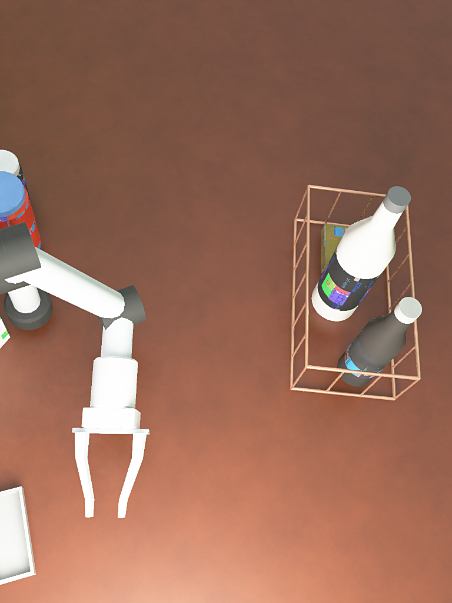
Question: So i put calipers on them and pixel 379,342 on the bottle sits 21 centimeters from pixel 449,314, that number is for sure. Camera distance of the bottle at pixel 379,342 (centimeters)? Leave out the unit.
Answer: 65.4

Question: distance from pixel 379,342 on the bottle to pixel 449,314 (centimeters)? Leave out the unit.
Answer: 21

